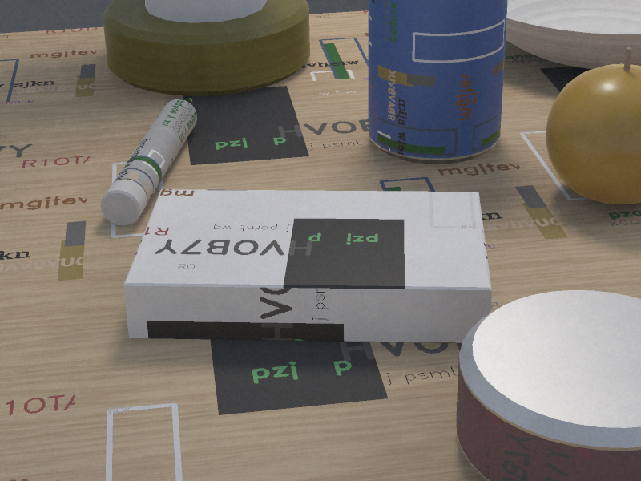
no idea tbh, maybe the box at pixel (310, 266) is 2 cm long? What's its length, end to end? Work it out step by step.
Depth ≈ 45.4 cm
Edges: (132, 263), (488, 267)
Size in the image = √((488 − 132)² + (267 − 263)²) = 356 px
Focal length ≈ 1220 px
Real size = depth × size in the image / focal length = 45.4 × 356 / 1220 = 13.2 cm
